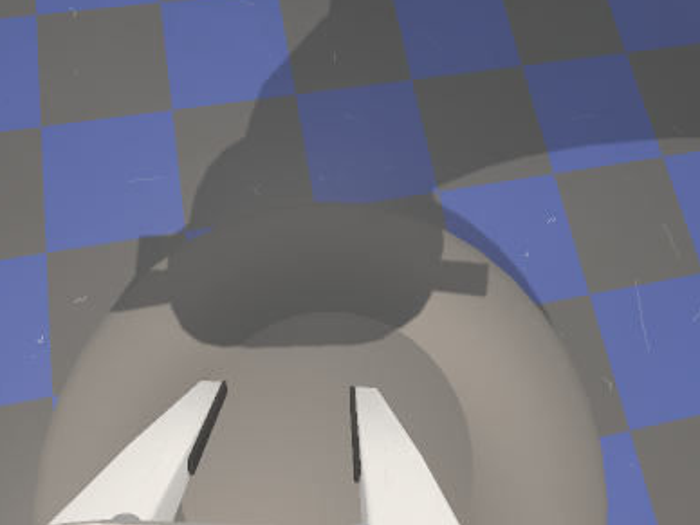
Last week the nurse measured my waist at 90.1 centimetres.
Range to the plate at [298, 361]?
about 14.7 centimetres
